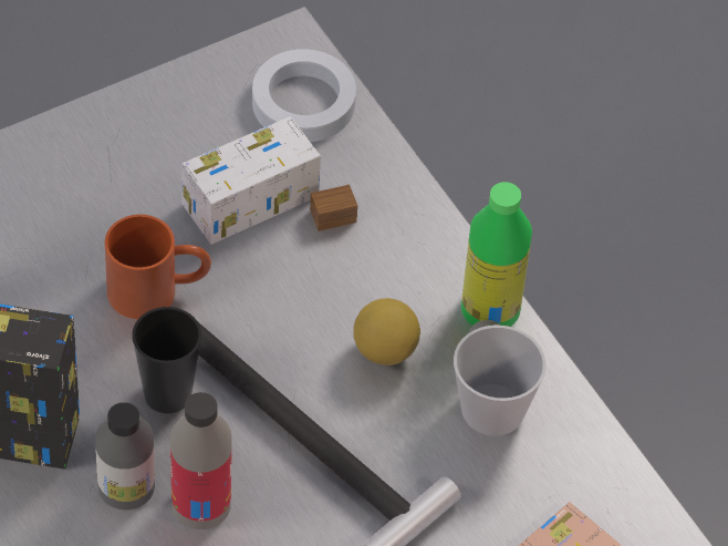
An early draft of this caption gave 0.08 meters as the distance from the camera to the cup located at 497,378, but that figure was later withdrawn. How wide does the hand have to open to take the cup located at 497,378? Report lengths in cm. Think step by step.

Distance ≈ 276.6 cm
Edge pixels: (457, 380), (541, 380)
Size in pixels = 541 - 457 = 84 px
Focal length ≈ 2830 px
True size = distance * size in pixels / focal length = 276.6 * 84 / 2830 = 8.2 cm
